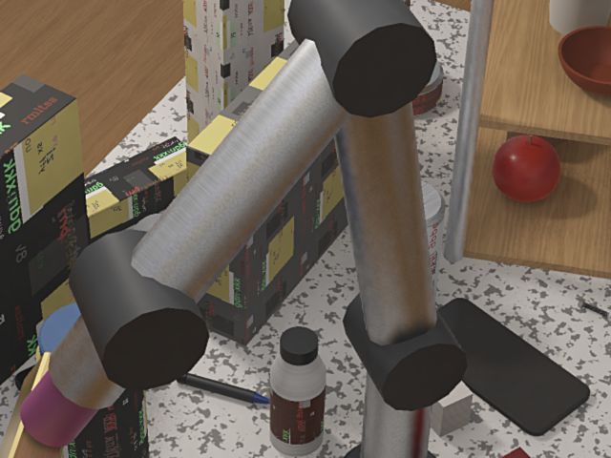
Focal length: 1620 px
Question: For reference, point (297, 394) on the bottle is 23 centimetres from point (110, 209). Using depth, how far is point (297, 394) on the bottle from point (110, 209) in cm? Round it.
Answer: 23 centimetres

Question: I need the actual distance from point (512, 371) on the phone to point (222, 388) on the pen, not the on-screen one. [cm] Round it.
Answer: about 18 centimetres

